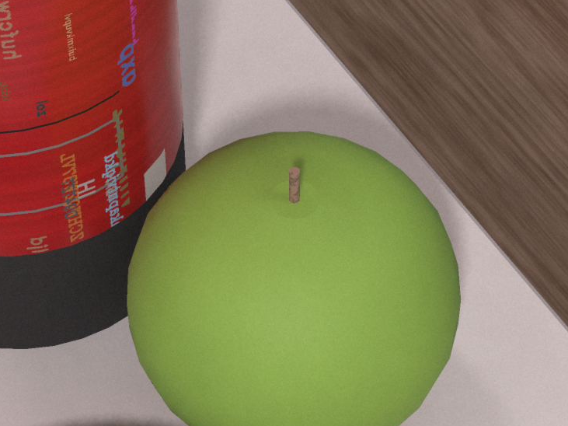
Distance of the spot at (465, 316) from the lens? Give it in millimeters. The spot at (465, 316) sits 570 millimetres from the camera.
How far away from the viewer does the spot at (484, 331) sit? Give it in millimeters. The spot at (484, 331) is at a depth of 567 millimetres.
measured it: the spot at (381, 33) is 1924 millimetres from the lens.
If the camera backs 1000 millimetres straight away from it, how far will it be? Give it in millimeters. It works out to 2924 millimetres.
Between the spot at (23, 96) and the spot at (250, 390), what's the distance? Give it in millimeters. Between the spot at (23, 96) and the spot at (250, 390), the distance is 85 millimetres.
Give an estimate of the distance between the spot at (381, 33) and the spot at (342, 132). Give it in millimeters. Straight-line distance, the spot at (381, 33) to the spot at (342, 132): 1323 millimetres.
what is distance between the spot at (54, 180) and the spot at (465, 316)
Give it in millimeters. The distance from the spot at (54, 180) to the spot at (465, 316) is 123 millimetres.
